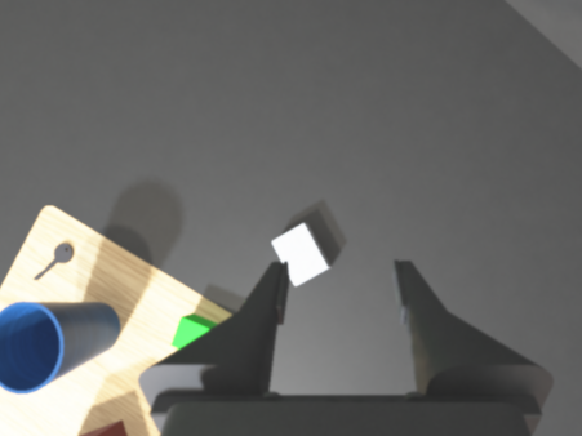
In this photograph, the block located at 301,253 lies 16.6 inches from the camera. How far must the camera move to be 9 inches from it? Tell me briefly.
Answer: Going by the figure you gave, it's 7.6 inches.
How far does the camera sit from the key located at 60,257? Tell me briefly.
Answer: It's 20.3 inches away.
